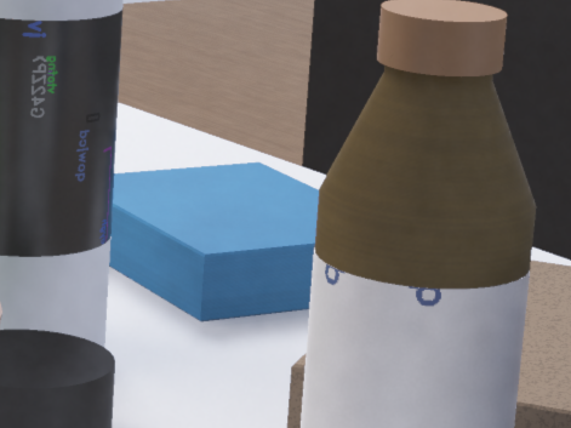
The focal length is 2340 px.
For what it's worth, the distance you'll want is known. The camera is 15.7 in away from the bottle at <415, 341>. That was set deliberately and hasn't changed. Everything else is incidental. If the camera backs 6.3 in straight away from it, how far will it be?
22 in

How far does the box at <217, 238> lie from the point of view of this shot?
23.3 in

